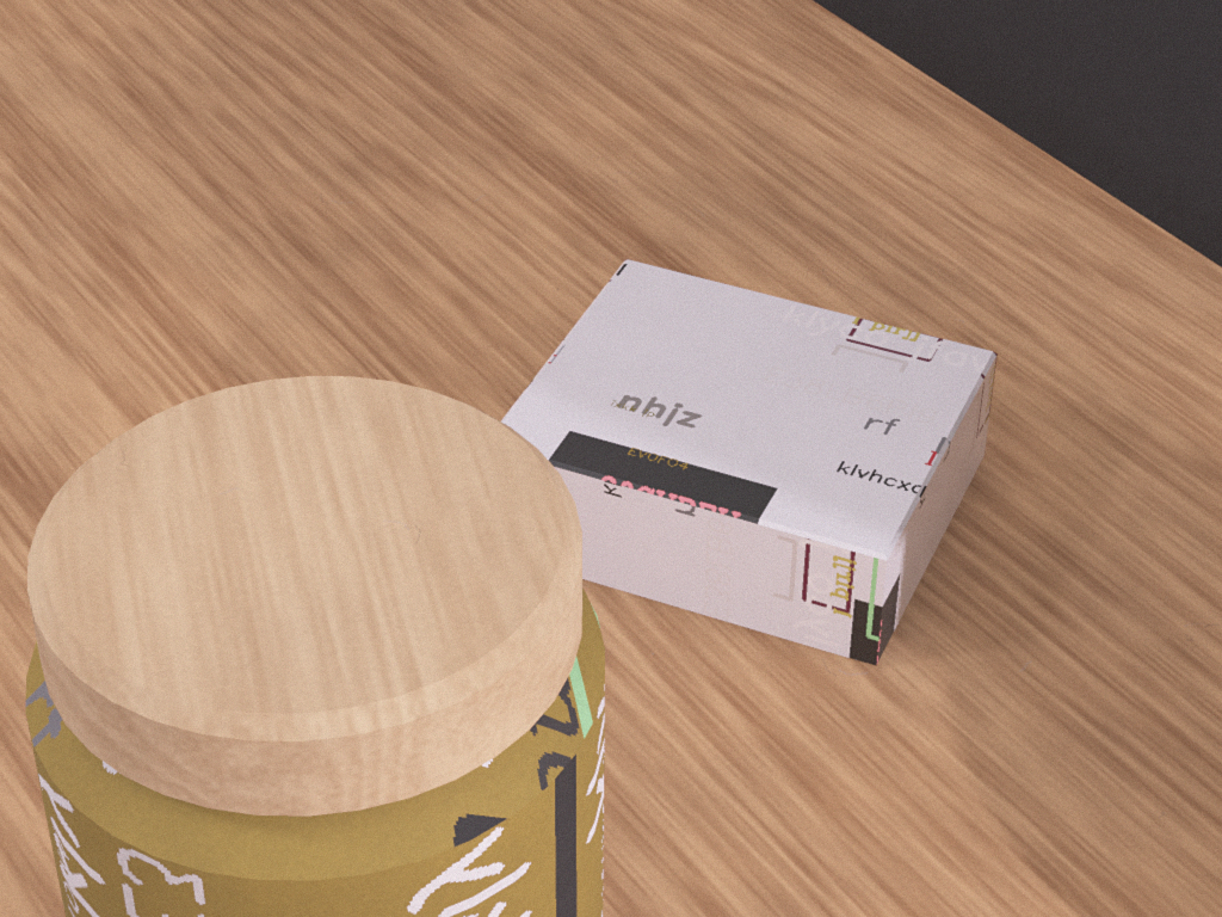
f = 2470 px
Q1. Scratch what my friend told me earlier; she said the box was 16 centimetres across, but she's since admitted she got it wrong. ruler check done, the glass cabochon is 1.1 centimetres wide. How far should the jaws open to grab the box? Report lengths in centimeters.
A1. 9

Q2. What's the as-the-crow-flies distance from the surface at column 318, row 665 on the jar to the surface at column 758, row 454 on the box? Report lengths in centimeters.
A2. 23.5

